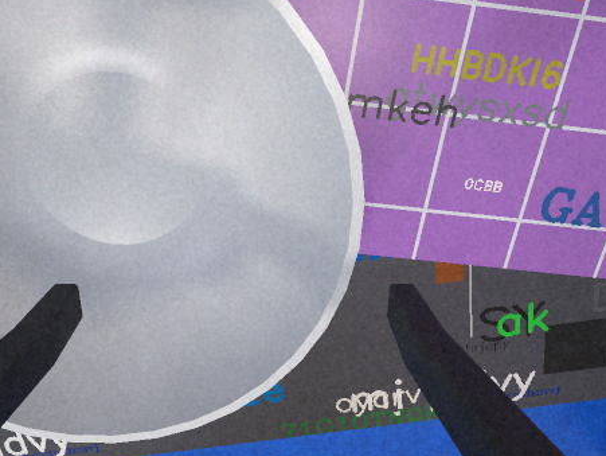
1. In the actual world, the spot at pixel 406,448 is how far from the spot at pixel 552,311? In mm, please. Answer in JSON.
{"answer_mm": 1002}
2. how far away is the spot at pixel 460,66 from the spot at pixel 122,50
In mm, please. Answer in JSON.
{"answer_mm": 110}
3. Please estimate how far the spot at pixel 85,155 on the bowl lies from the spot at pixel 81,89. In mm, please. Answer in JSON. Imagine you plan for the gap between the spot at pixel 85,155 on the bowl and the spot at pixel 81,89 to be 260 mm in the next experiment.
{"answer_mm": 22}
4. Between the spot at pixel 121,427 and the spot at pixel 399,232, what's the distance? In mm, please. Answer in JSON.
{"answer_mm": 116}
